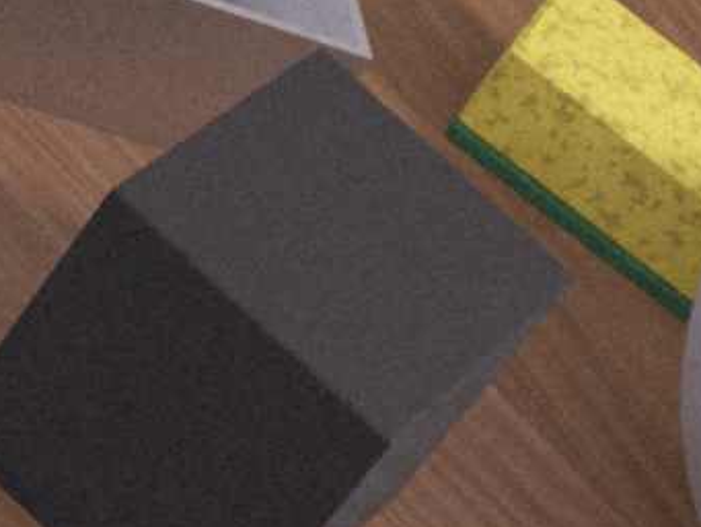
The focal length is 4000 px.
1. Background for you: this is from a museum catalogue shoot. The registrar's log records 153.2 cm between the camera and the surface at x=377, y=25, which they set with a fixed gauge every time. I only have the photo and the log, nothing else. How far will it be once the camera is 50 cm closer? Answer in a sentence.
It works out to 103.2 cm.
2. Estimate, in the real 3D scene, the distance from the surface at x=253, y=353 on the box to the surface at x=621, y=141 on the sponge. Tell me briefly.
Straight line: 34.4 cm.
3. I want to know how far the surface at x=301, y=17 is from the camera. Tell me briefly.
142.9 cm.
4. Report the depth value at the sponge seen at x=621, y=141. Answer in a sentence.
That's 147.8 cm.
